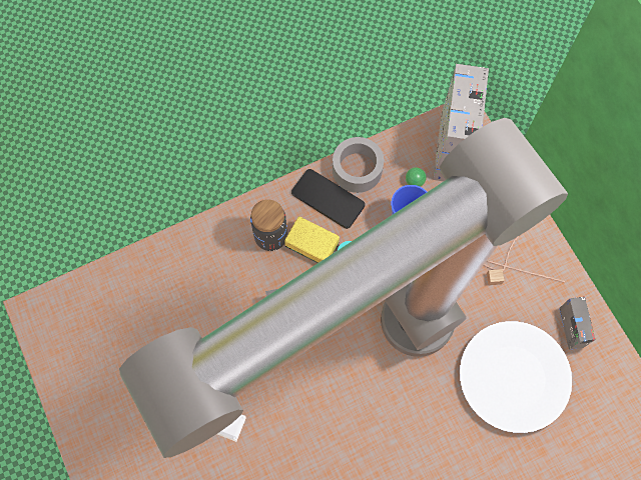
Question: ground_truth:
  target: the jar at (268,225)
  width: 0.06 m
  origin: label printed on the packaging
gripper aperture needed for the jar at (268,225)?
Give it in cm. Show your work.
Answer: Physical span ≈ 6.0 cm (given)
Answer: 6.0 cm
